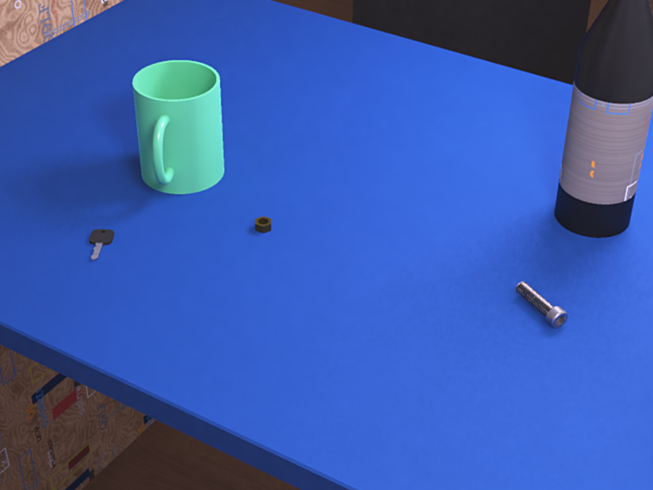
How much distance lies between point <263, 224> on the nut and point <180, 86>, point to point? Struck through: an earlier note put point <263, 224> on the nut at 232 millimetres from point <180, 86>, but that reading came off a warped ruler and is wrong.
about 190 millimetres
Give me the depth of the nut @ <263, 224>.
about 1177 millimetres
